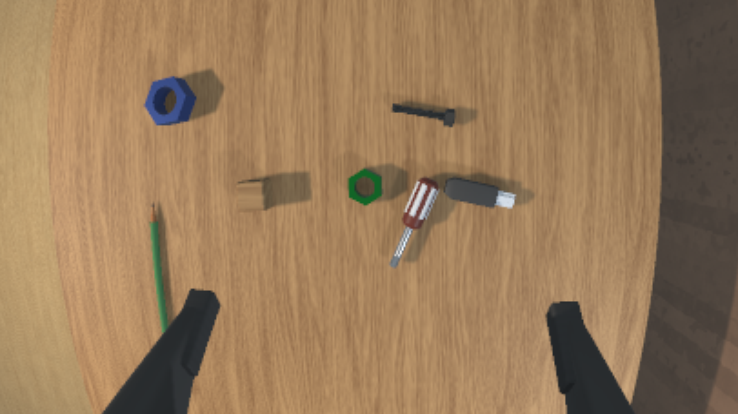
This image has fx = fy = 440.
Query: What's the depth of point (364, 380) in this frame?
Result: roughly 383 millimeters
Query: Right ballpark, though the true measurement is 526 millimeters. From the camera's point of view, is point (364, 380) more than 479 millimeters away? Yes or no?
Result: yes
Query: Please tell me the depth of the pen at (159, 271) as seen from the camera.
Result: roughly 523 millimeters
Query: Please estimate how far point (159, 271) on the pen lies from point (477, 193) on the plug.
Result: roughly 408 millimeters
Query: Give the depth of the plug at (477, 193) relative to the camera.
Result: roughly 461 millimeters
